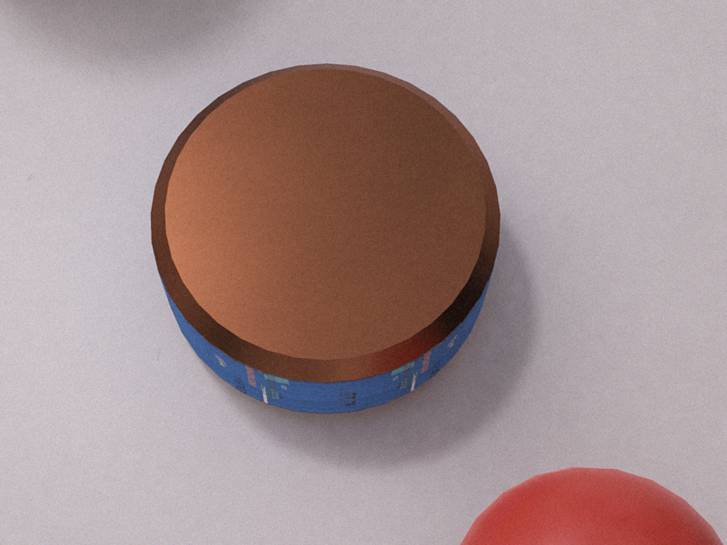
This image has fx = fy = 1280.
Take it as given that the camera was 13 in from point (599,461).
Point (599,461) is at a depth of 13 in.
